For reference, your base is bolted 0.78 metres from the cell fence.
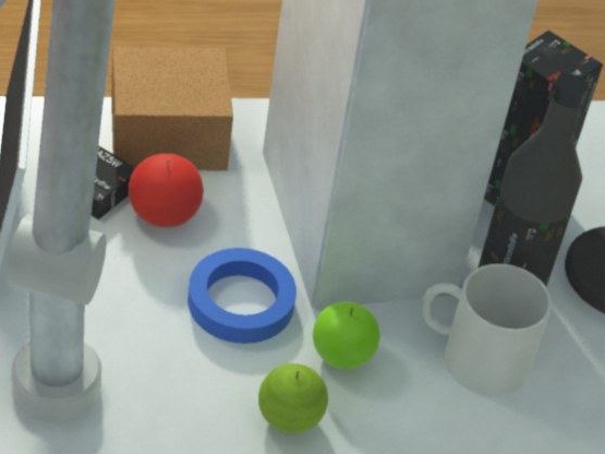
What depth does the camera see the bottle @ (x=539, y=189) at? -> 1.55 metres
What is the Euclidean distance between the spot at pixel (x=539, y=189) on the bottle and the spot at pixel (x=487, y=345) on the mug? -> 0.16 metres
